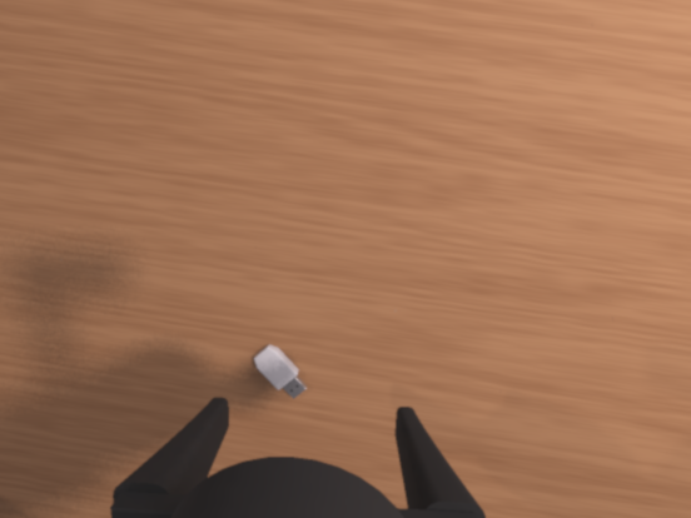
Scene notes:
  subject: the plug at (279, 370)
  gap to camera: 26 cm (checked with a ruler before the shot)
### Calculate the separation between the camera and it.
26 cm.

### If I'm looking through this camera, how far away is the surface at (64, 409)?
Depth: 27.6 cm.

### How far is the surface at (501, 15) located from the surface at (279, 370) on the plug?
Straight line: 26 cm.

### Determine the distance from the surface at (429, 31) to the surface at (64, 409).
36.4 cm

